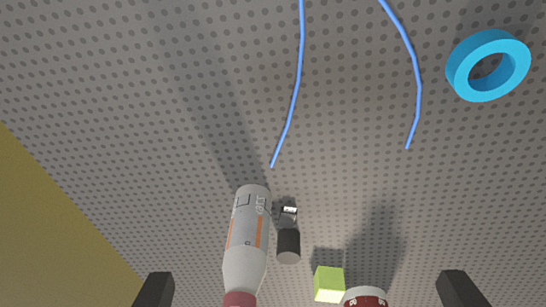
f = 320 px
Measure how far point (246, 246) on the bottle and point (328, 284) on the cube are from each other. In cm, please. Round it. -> 20
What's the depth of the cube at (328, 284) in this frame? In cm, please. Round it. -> 45
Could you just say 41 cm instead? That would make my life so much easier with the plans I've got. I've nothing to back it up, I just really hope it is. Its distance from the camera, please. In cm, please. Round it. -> 45
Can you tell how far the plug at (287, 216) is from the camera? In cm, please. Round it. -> 38
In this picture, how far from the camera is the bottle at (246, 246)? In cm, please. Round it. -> 30
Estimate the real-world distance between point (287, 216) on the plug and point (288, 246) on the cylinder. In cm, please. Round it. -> 4
